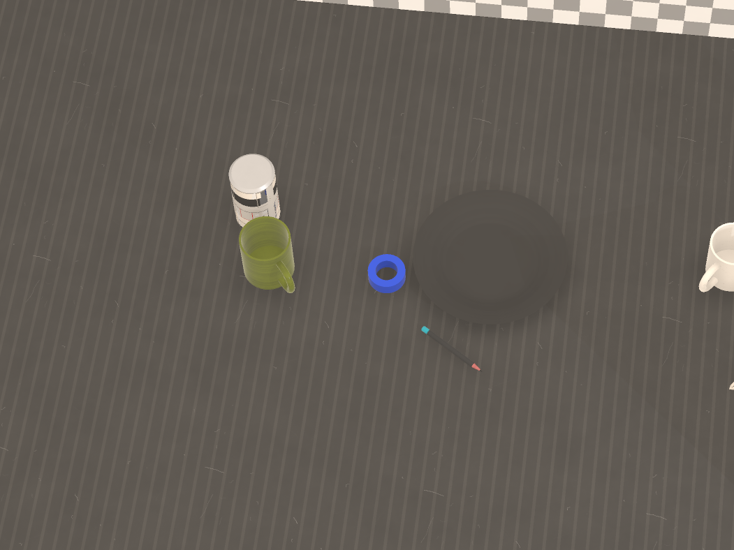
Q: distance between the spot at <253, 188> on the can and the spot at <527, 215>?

0.41 m

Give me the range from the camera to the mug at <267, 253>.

3.49 m

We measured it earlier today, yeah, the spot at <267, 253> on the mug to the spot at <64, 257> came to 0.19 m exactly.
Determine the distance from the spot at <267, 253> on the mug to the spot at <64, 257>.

0.19 m

